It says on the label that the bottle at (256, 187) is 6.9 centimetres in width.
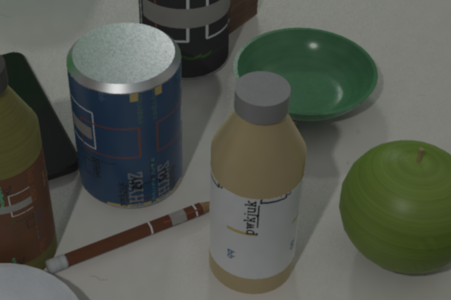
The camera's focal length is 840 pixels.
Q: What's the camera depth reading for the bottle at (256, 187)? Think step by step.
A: Actual size = 6.9 cm, as given
Endpoints: (210, 180), (302, 184)
Size in the image = √((302 - 210)² + (184 - 180)²) = 92 px
Distance = focal length × actual size / size in the image = 840 × 6.9 / 92 = 63.0 cm
